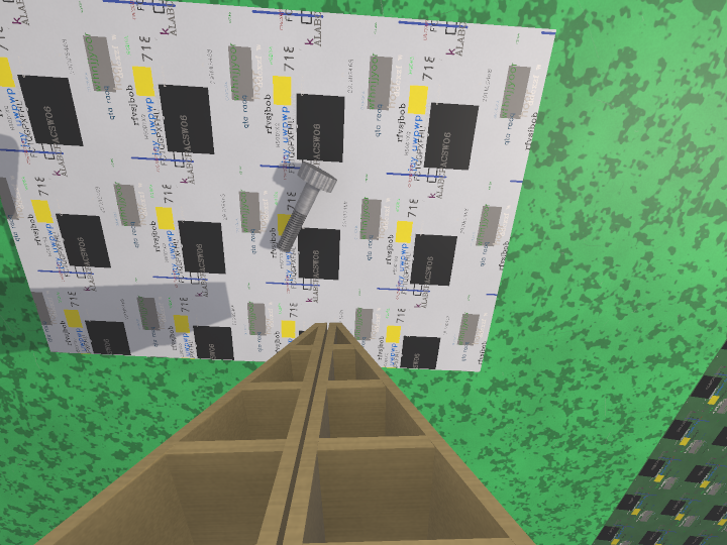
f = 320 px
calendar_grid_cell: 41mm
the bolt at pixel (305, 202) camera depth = 123mm.
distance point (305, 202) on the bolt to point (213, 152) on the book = 42mm.
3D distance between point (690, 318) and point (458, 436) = 147mm.
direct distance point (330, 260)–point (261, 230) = 32mm.
